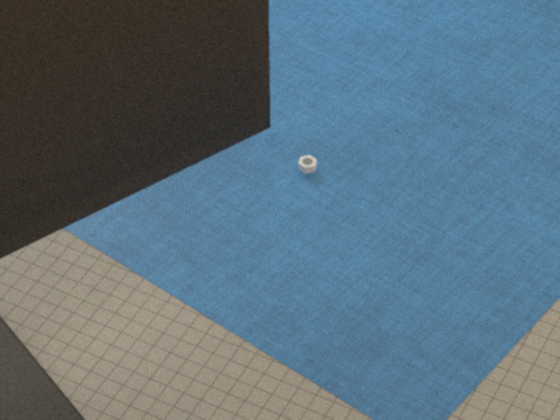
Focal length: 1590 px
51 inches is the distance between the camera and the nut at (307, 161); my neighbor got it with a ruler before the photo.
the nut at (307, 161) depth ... 51 inches
